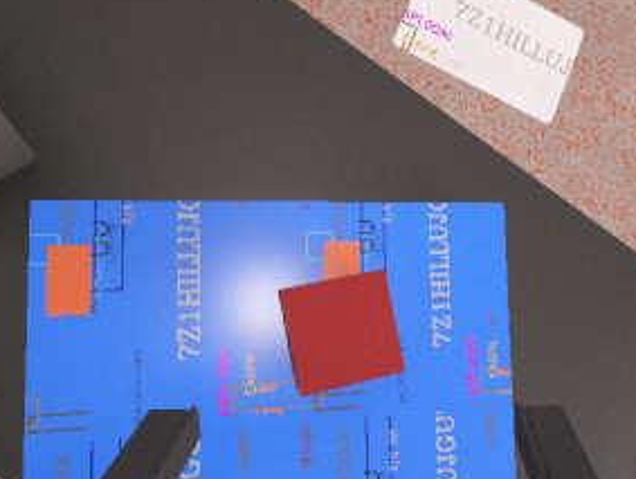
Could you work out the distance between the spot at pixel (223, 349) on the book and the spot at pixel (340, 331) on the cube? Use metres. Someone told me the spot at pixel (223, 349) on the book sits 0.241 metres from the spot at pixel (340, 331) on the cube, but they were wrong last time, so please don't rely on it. 0.054 metres
